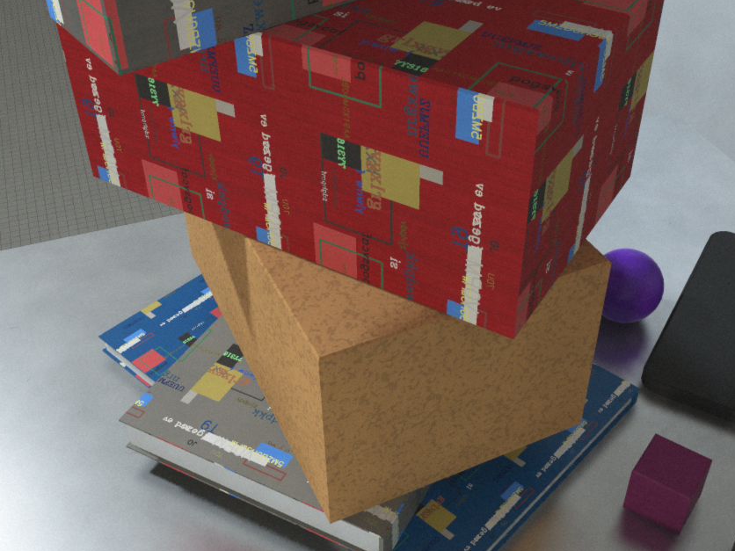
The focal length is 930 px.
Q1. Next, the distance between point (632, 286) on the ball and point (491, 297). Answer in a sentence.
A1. Going straight from point (632, 286) on the ball to point (491, 297) covers 7.4 inches.

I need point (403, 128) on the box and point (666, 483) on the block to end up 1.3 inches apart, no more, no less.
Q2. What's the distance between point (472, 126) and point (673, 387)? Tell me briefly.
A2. Straight-line distance, point (472, 126) to point (673, 387): 9.2 inches.

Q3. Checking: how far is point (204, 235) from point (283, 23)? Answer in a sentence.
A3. The distance from point (204, 235) to point (283, 23) is 6.5 inches.

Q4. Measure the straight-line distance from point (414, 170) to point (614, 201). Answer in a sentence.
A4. Measured in 3D, the distance from point (414, 170) to point (614, 201) is 12.7 inches.

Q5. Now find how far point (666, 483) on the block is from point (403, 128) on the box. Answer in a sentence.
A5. Going straight from point (403, 128) on the box to point (666, 483) on the block covers 7.9 inches.

